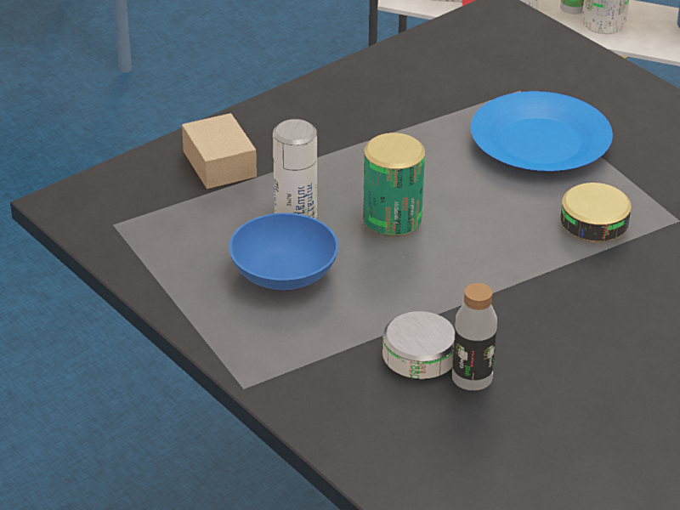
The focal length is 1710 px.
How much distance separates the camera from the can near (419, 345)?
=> 191 cm
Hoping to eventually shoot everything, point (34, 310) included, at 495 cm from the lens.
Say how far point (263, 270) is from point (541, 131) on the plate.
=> 47 cm
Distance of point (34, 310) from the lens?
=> 310 cm
